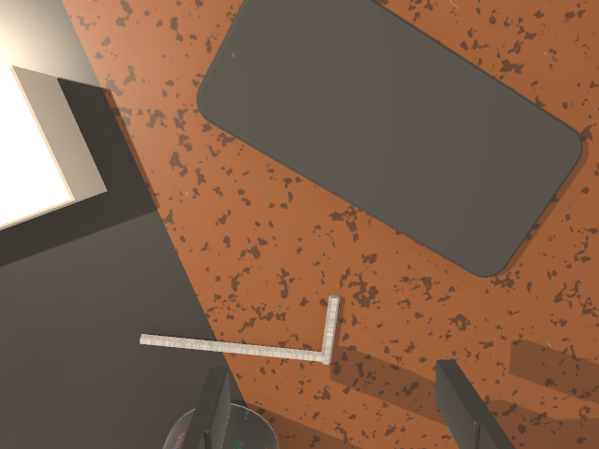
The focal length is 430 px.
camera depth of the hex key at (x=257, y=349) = 19.1 cm
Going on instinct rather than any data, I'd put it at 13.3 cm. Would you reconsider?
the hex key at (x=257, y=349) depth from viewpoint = 19.1 cm
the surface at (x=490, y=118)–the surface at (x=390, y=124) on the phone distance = 3.9 cm
